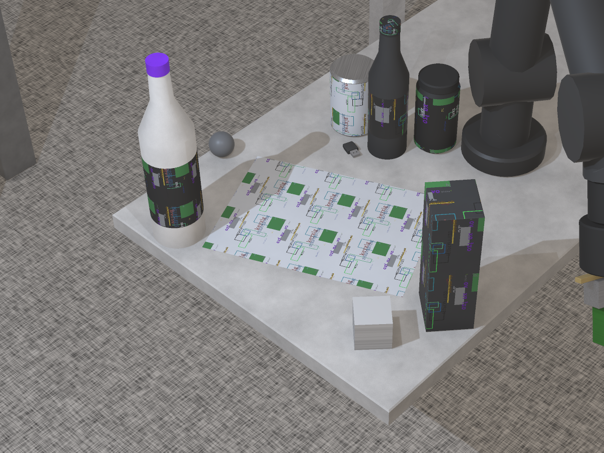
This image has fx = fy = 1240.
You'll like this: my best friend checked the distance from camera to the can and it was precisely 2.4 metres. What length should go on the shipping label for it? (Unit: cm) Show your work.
Distance from the camera ≈ 240.0 cm, as given
Opposite edges: (345, 135), (352, 54)
Size in pixels = √((352 - 345)² + (135 - 54)²) = 81 px
True size = distance from the camera × size in pixels / focal length = 240.0 × 81 / 1240 = 15.7 cm
